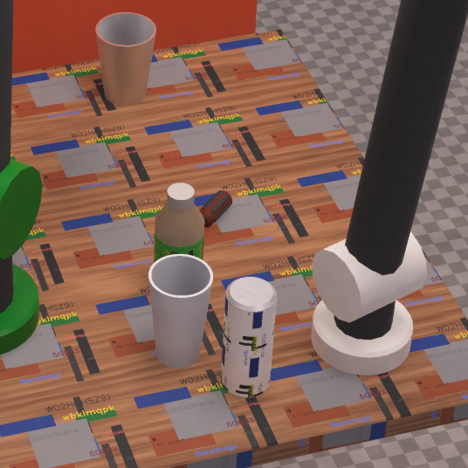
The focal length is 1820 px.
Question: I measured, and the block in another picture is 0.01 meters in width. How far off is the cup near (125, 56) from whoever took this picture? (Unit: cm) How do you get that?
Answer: True size ≈ 6.6 cm
Opposite edges: (99, 58), (151, 58)
Size in pixels = 151 - 99 = 52 px
Depth = focal length * true size / size in pixels = 1820 * 6.6 / 52 = 231.0 cm
